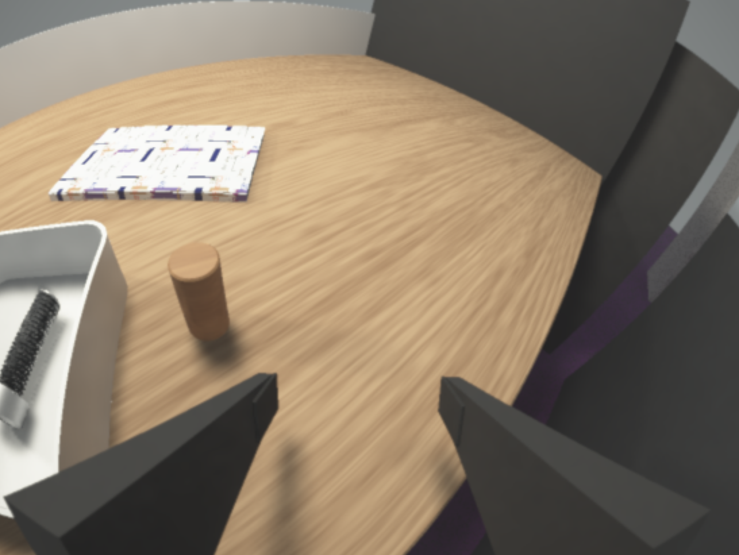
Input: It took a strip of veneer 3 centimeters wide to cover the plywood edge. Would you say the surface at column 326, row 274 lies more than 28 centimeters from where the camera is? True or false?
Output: false
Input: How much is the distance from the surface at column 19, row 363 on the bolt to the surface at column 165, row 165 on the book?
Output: 22.8 centimeters
